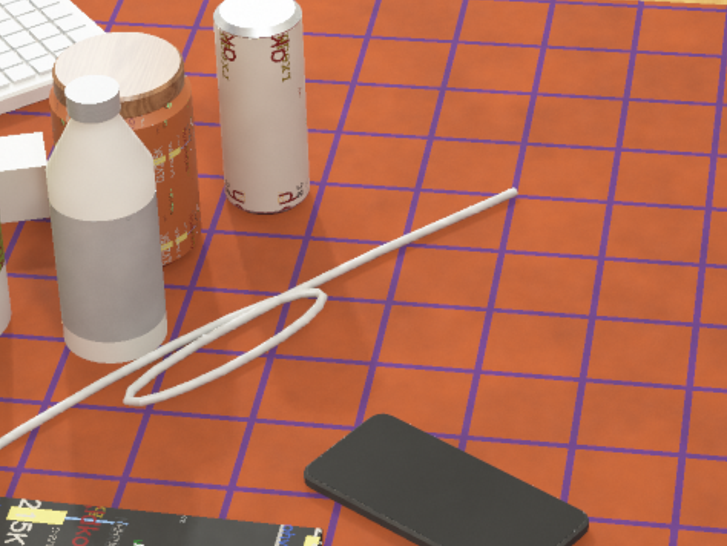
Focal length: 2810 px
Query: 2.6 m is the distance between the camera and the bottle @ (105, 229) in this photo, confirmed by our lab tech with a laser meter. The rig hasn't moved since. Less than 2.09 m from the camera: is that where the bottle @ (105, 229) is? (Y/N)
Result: N
